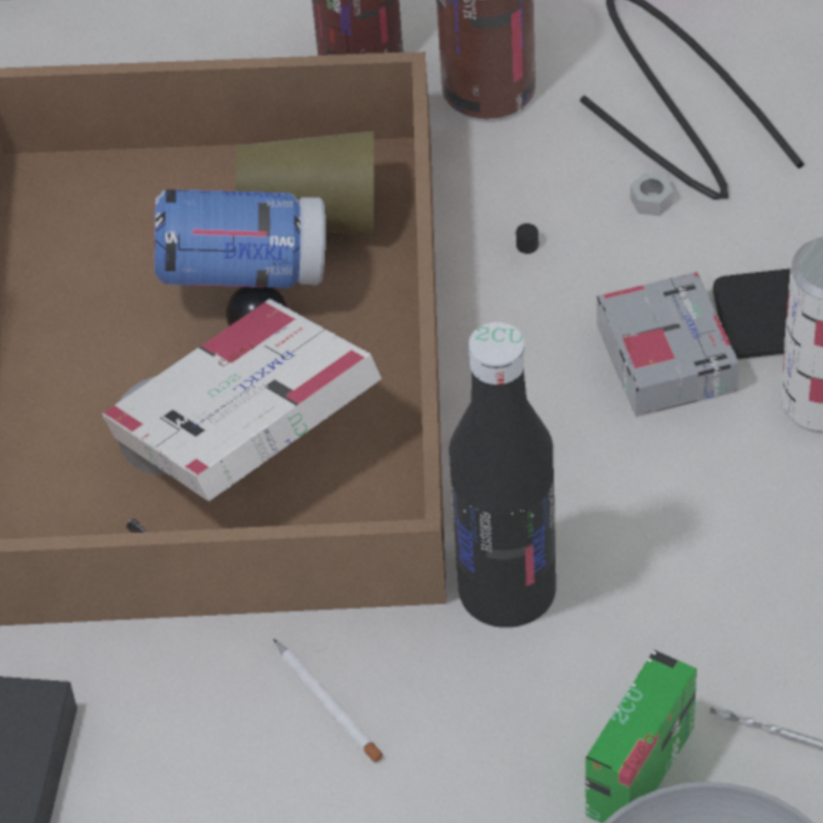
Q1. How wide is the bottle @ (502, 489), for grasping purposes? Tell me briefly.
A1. Just about 0.06 meters.

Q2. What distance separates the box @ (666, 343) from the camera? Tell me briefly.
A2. Roughly 1.83 meters.

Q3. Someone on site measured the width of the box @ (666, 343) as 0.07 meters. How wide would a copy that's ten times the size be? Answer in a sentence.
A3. Going by the figure you gave, it's 0.7 meters.

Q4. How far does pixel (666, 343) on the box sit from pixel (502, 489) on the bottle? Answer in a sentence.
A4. It comes to 0.23 meters.

